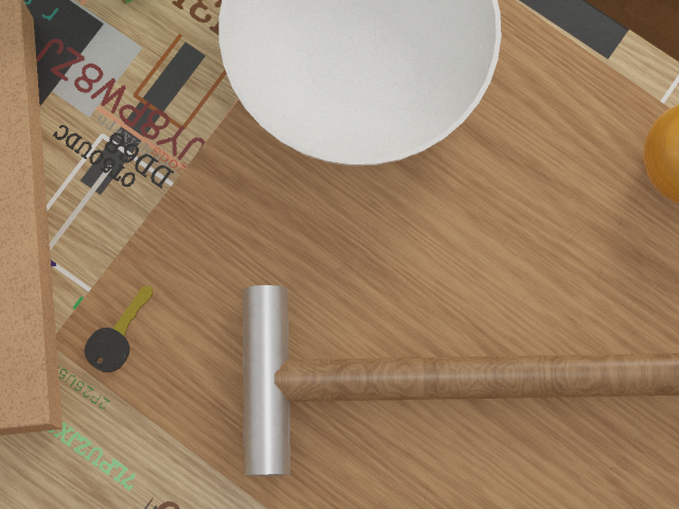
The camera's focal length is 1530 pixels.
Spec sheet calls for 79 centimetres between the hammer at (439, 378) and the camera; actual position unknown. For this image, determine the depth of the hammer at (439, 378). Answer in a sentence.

The range from the camera to the hammer at (439, 378) is 89.2 centimetres.

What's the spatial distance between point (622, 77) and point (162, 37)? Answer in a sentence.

The Euclidean distance from point (622, 77) to point (162, 37) measures 28.7 centimetres.

